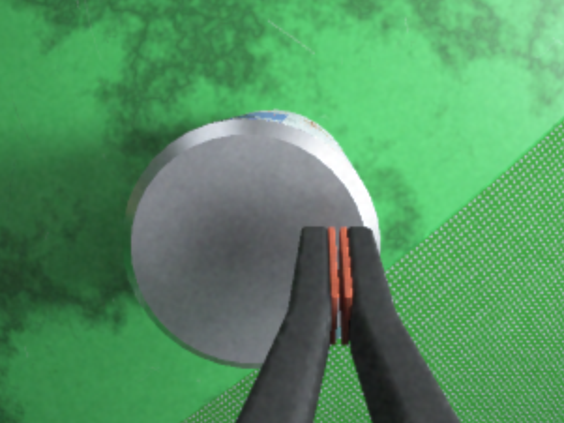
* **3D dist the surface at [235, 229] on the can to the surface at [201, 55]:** 12.7 cm
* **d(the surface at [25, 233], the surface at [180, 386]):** 11.4 cm
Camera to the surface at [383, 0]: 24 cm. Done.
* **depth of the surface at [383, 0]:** 24 cm
